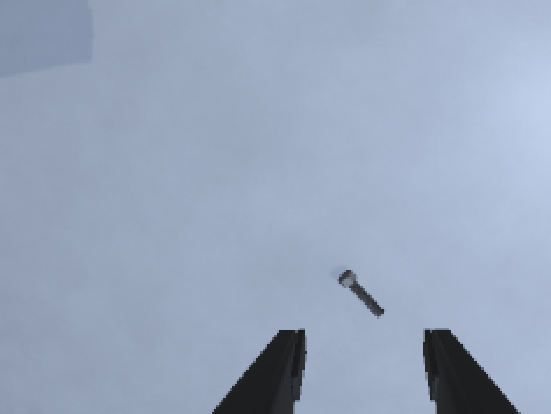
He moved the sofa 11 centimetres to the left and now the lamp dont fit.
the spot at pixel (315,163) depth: 28.5 centimetres
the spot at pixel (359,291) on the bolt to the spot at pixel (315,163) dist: 7.8 centimetres
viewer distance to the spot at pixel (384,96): 26.6 centimetres
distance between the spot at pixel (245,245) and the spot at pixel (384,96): 11.5 centimetres
